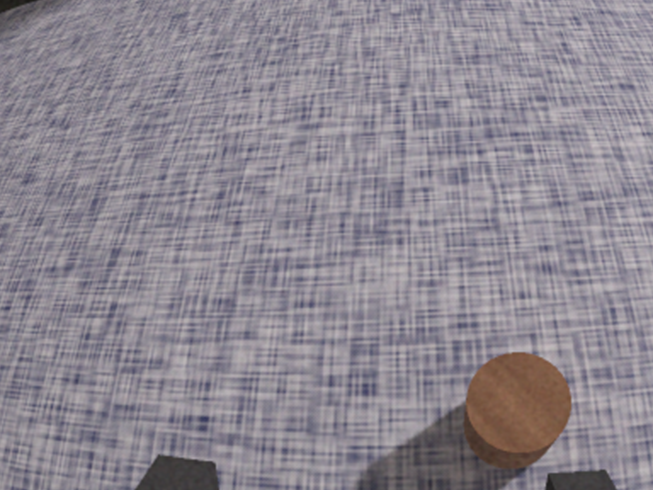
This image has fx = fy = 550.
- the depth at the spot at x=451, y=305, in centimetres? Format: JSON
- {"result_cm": 17.2}
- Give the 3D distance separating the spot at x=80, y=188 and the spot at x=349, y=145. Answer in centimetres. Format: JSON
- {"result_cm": 12.6}
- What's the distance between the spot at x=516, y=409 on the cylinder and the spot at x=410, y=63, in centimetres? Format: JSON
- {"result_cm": 17.1}
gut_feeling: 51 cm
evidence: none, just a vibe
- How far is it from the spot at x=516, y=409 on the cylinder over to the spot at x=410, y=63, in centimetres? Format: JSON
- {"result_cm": 17.1}
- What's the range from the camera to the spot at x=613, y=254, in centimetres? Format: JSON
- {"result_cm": 17}
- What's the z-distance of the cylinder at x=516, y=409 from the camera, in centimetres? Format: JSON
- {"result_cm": 12.8}
